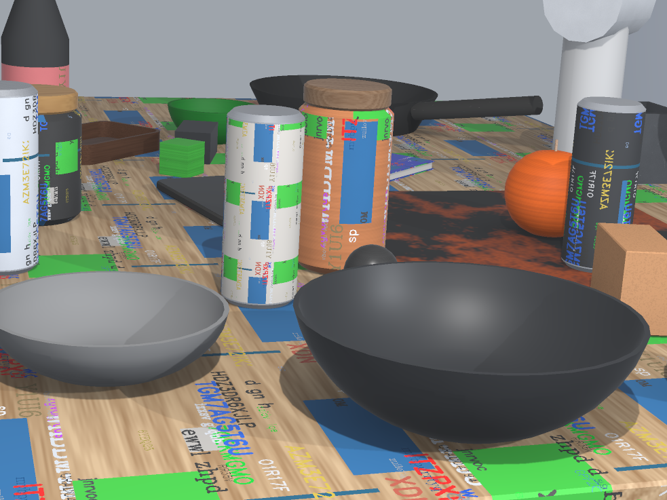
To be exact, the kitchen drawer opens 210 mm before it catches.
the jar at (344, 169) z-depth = 923 mm
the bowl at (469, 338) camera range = 771 mm
